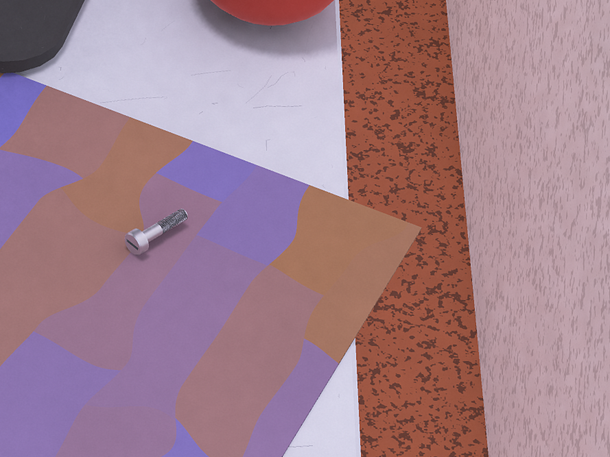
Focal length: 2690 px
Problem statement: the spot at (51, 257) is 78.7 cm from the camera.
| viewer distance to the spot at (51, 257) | 78.7 cm. |
